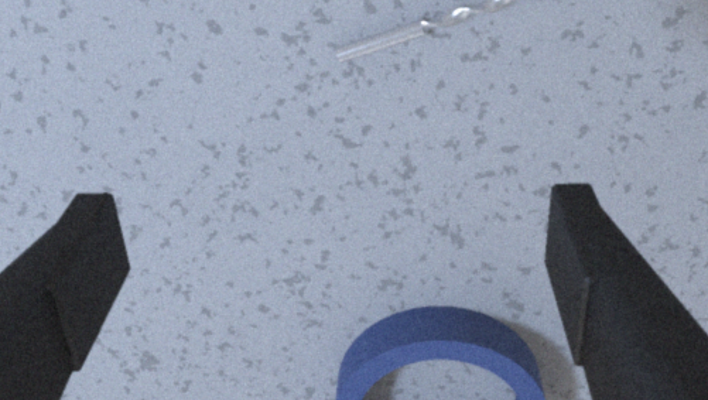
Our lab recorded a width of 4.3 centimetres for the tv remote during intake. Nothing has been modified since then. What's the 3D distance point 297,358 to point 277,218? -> My estimate is 7.8 centimetres.
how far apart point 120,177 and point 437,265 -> Approximately 14 centimetres.
